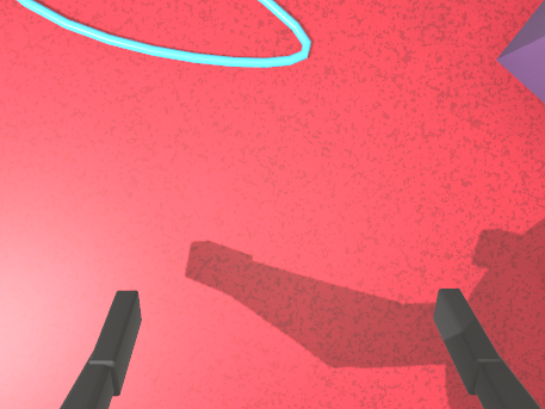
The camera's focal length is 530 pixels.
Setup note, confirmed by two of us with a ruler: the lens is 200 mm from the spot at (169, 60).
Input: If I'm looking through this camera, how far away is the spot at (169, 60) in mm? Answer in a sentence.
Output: I'll go with the given 200 mm.
